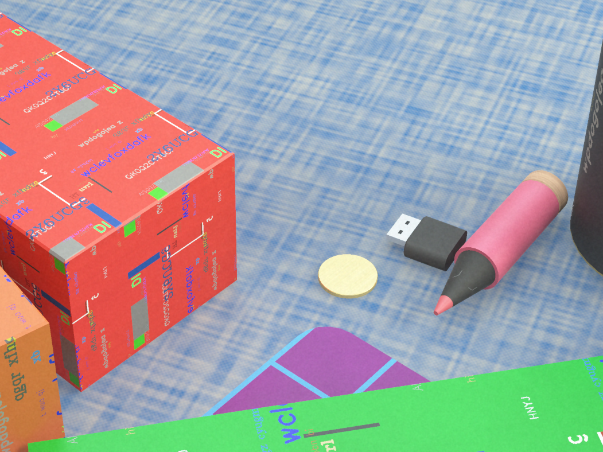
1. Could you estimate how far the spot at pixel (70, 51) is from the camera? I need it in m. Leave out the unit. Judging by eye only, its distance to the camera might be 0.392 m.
0.667
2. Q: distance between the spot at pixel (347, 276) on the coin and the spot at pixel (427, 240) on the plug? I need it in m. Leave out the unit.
0.034
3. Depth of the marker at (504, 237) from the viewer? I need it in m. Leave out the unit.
0.55
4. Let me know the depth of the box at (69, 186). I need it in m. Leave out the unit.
0.5
